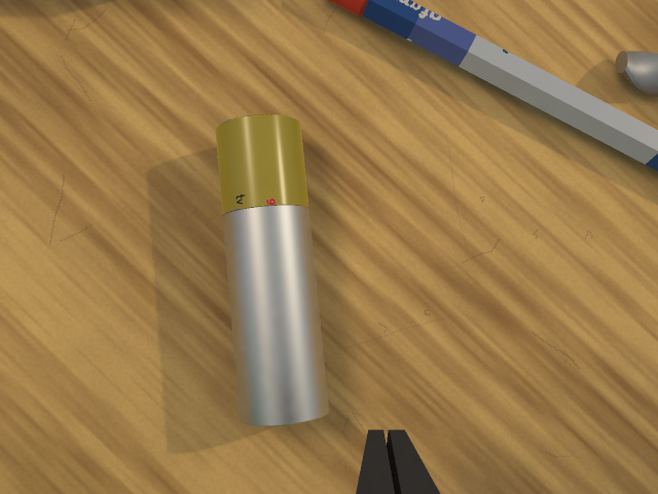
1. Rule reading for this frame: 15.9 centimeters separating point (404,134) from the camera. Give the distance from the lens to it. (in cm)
15.9 centimeters.
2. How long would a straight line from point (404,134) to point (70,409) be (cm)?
11.1 centimeters.
